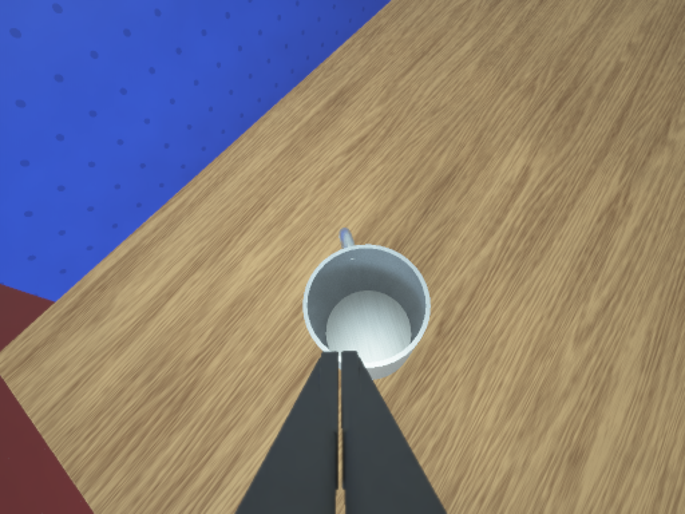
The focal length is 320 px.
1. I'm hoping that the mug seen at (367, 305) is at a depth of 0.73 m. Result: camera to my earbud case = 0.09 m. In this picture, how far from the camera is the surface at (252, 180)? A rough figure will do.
About 0.39 m.
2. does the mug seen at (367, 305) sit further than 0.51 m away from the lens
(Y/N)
N.
